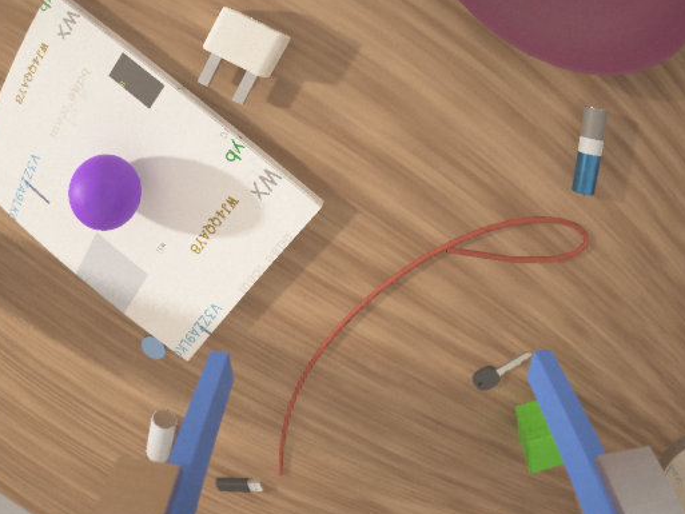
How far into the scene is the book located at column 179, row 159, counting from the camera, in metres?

0.234m

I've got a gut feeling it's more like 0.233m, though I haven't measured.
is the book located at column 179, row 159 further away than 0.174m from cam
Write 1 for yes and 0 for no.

1

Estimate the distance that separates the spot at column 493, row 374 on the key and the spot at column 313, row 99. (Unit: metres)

0.216m

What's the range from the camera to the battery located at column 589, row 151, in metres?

0.215m

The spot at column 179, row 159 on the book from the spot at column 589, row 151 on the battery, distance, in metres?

0.229m

